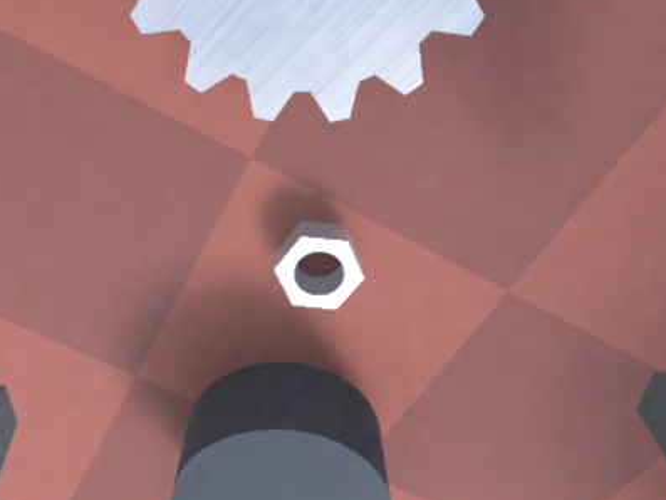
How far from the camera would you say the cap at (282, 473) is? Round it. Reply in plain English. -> The cap at (282, 473) sits 11cm from the camera.
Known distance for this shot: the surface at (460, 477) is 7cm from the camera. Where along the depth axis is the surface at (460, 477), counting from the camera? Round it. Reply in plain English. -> Measured from the camera, the surface at (460, 477) is 7cm away.
